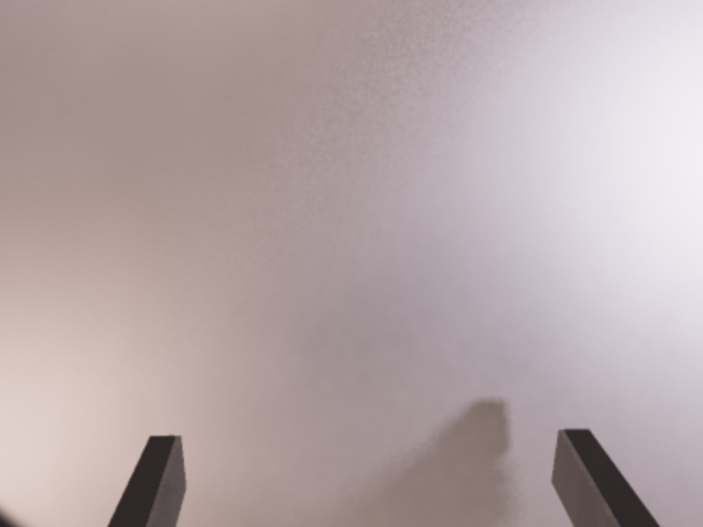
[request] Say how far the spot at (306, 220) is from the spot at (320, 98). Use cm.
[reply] Approximately 3 centimetres
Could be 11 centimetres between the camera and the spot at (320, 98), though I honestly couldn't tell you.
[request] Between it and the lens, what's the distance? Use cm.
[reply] Approximately 16 centimetres
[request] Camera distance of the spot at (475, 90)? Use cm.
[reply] Approximately 16 centimetres
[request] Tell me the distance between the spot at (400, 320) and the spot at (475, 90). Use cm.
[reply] Approximately 6 centimetres
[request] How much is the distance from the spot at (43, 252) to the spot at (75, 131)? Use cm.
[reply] Approximately 3 centimetres
